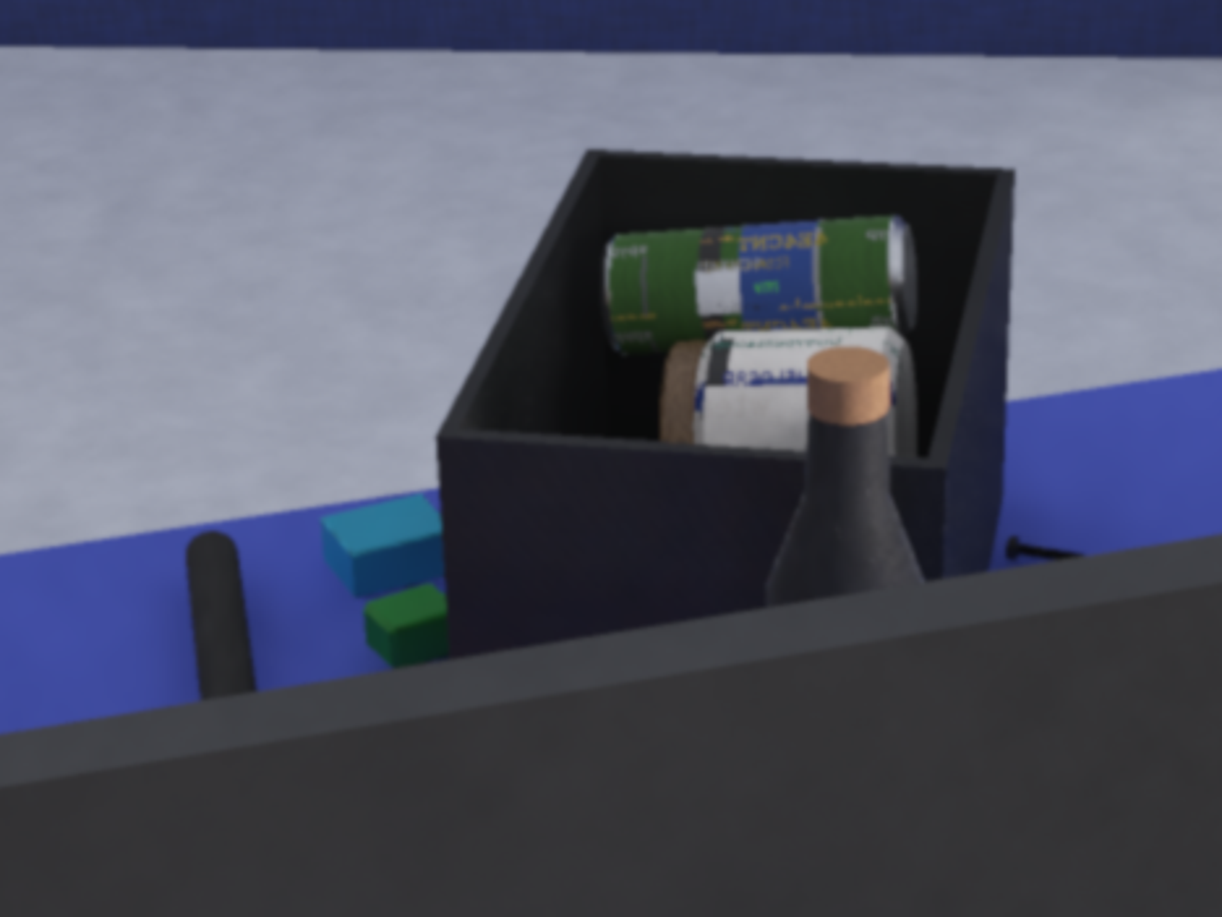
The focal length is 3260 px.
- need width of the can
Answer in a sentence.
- For the can, the width is 0.05 m.
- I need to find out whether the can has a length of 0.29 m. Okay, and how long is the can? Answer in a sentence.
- Along its longest axis, the can measures 0.14 m.
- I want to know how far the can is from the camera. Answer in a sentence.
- The distance from the camera to the can is 1.42 m.
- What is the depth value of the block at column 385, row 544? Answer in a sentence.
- Along the camera's viewing axis, the block at column 385, row 544 is 1.51 m out.
